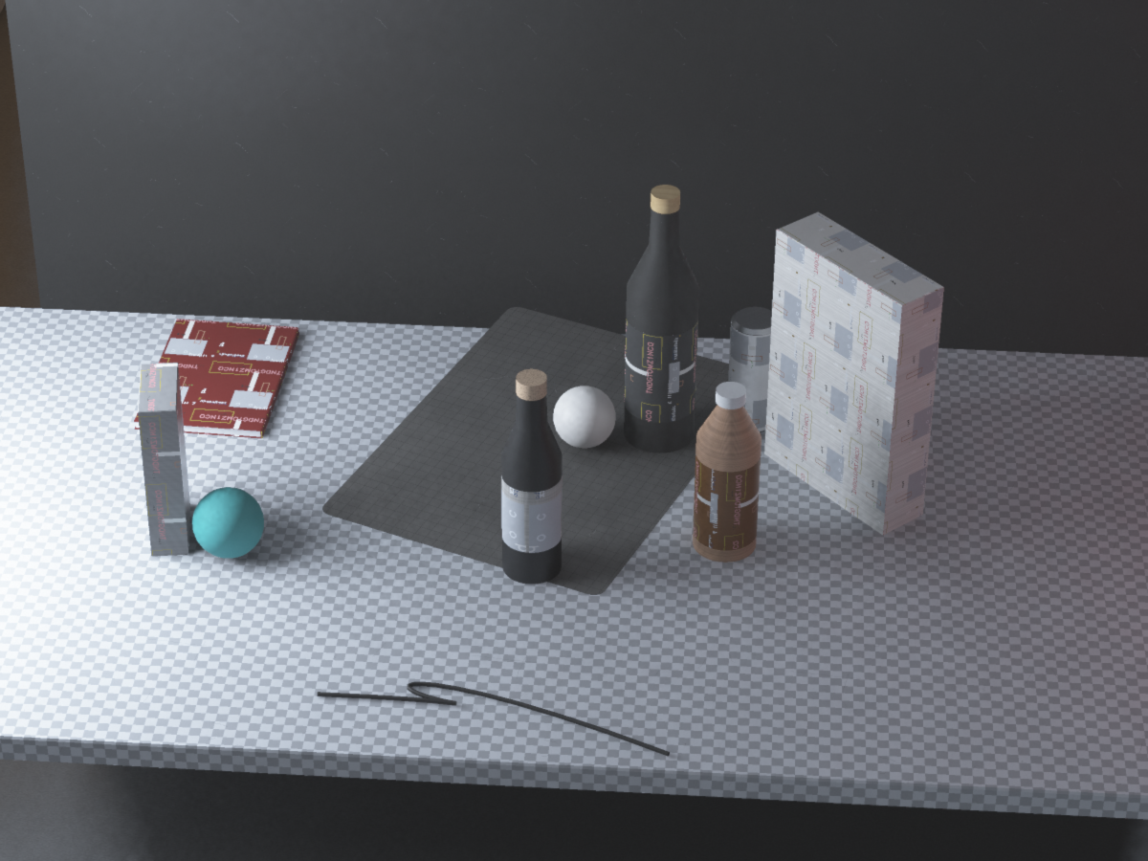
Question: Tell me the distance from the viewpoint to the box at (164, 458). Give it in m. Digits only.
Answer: 2.94

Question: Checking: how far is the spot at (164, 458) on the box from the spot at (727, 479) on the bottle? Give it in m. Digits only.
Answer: 0.56

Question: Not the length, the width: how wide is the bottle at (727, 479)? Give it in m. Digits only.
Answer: 0.06

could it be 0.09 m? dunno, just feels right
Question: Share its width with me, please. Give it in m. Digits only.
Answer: 0.06

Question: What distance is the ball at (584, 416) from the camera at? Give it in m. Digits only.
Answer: 3.13

